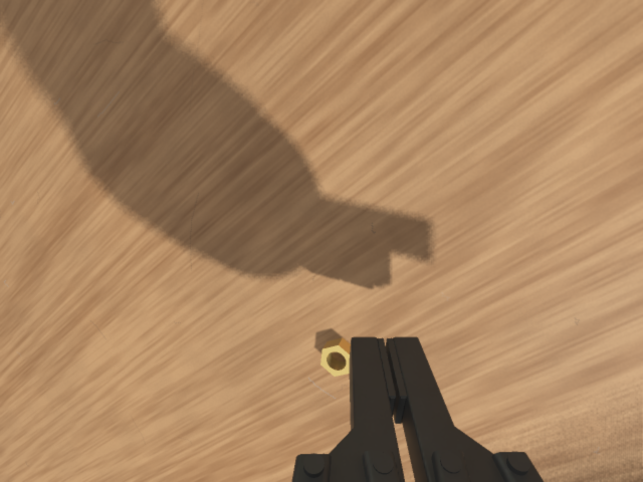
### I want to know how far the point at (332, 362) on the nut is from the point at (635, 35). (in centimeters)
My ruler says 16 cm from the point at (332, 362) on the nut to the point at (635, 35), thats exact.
16 cm

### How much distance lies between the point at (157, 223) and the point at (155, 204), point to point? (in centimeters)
Approximately 1 cm

